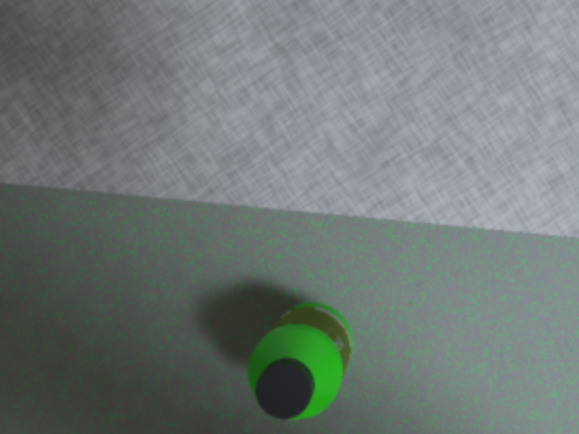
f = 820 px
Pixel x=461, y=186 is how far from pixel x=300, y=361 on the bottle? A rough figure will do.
About 0.16m.

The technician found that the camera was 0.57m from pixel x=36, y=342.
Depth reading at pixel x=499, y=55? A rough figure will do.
About 0.5m.

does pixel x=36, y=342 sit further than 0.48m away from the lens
Yes.

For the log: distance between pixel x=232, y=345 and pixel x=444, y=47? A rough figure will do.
About 0.24m.

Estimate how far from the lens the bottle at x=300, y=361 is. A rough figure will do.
About 0.44m.

